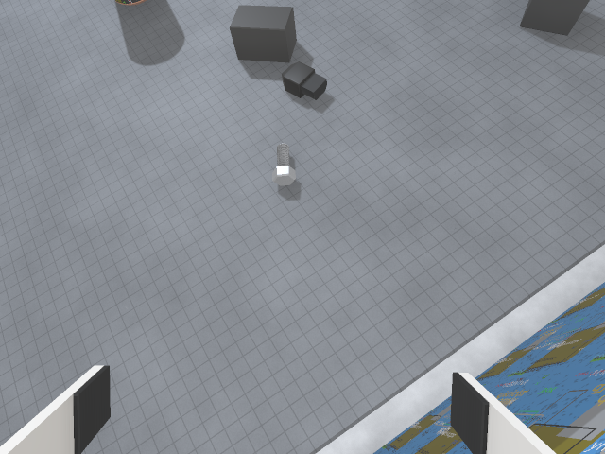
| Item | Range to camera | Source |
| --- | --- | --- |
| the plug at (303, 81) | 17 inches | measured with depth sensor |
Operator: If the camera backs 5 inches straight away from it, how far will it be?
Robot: 22 inches.
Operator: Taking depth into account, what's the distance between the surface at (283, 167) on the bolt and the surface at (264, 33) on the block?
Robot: ~7 inches.
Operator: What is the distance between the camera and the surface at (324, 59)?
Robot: ~18.6 inches.
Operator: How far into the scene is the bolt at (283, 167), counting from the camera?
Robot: ~15.1 inches.
